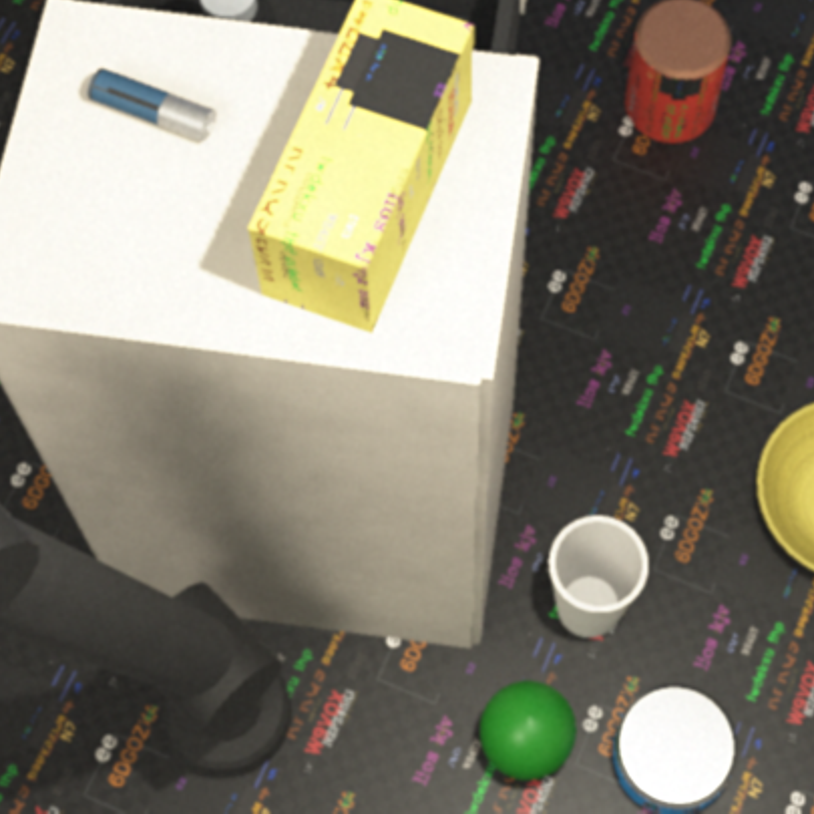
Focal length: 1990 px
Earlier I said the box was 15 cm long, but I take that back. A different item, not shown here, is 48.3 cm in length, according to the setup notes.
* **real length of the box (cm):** 15.9
